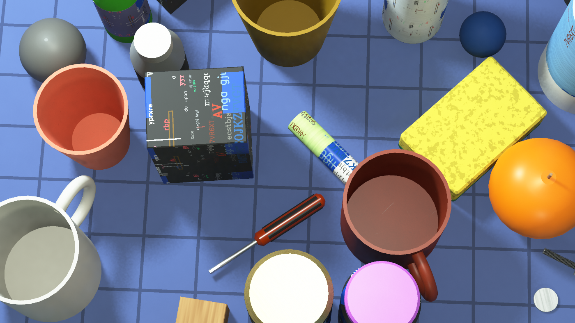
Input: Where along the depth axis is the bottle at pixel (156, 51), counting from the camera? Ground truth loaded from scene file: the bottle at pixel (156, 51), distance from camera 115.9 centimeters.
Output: 115.9 centimeters
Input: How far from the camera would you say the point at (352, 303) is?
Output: 106.5 centimeters
